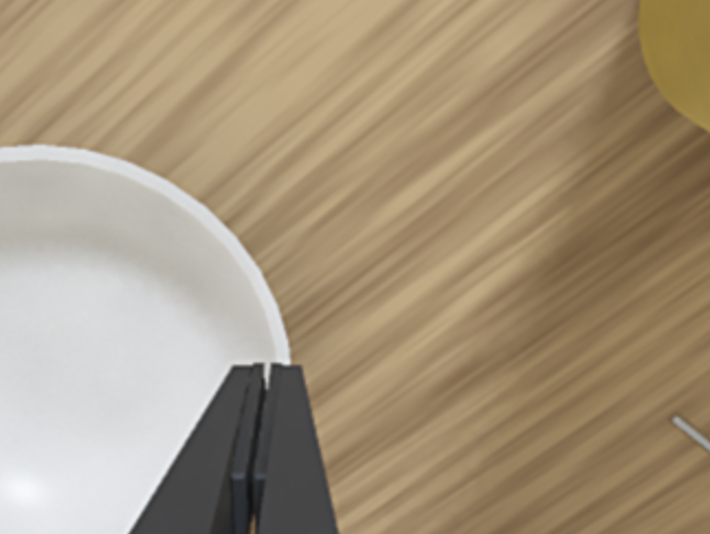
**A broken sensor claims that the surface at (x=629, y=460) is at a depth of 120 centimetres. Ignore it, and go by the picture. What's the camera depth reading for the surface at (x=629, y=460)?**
21.8 centimetres

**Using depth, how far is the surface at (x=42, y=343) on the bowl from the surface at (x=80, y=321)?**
1.2 centimetres

